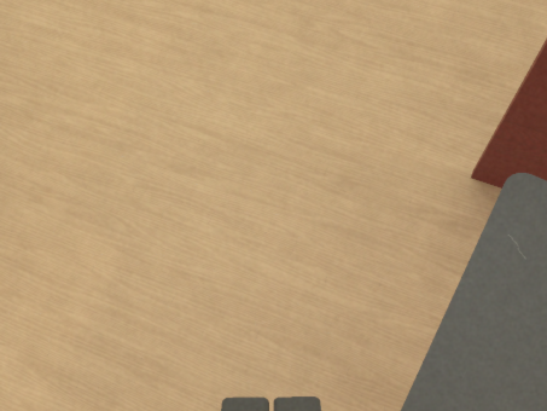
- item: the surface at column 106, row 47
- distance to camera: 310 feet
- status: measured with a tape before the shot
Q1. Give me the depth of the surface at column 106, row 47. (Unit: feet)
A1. 310 feet can't be right. It looks like about 4.9 feet.

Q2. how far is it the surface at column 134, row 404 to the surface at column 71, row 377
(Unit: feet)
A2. 0.5 feet

